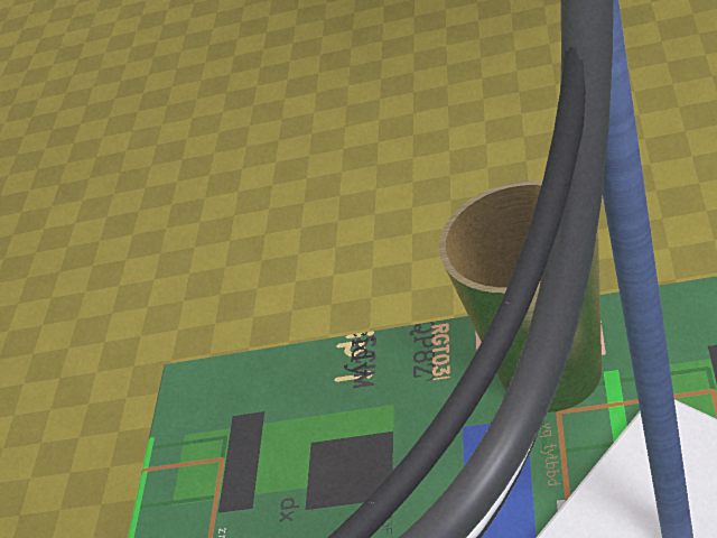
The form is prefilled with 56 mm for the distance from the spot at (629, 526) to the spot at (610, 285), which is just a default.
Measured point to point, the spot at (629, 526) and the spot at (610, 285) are 1060 mm apart.
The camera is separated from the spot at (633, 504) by 472 mm.
